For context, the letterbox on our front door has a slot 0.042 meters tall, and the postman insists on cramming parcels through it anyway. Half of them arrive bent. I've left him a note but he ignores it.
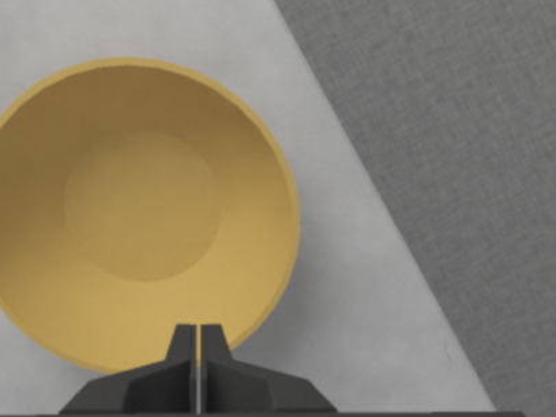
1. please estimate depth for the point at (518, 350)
1.04 meters from the camera.
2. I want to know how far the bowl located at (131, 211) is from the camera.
The camera is 0.26 meters from the bowl located at (131, 211).
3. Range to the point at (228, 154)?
Close to 0.25 meters.
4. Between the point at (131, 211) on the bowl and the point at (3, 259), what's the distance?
Around 0.059 meters, point to point.
